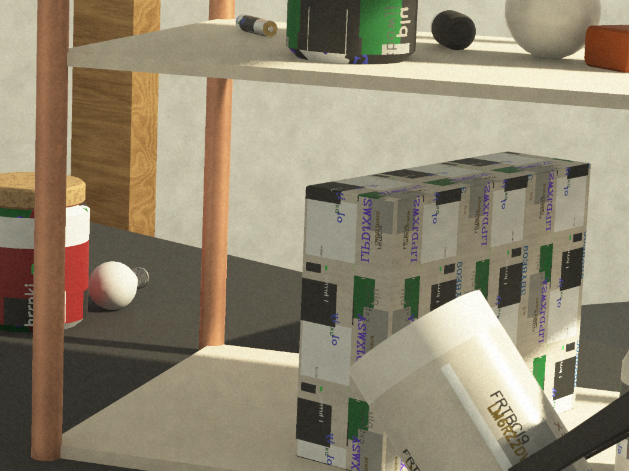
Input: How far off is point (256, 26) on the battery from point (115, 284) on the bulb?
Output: 13 in
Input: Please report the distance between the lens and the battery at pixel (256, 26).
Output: 50 in
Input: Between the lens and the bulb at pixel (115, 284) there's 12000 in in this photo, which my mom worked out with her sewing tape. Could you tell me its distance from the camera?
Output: About 60.3 in, going by the photo. Is 12000 in a typo?
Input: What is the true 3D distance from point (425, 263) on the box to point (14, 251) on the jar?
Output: 16.4 in
